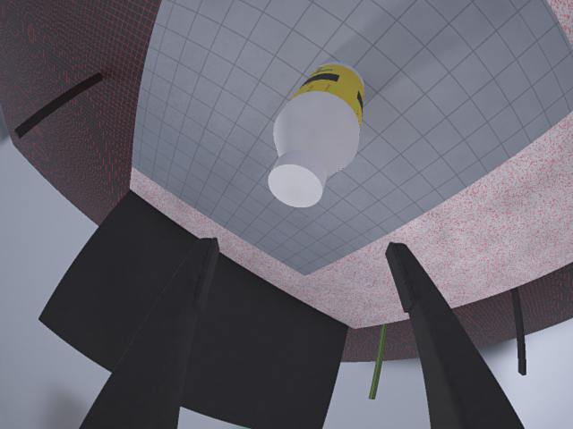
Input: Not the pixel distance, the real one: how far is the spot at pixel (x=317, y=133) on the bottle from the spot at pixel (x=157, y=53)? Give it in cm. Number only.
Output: 27.7
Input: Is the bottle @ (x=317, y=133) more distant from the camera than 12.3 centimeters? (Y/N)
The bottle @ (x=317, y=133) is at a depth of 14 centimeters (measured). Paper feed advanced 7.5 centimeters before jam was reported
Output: Y
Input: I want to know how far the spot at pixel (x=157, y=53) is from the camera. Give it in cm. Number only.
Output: 25.8
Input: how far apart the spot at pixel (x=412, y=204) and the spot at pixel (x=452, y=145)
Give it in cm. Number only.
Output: 10.7
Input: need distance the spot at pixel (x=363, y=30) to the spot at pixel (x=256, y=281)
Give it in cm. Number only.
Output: 62.7
